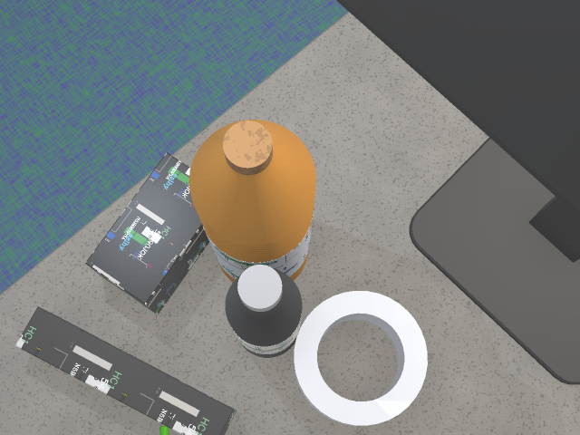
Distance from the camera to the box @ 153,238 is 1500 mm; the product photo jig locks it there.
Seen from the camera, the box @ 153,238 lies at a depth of 1500 mm.
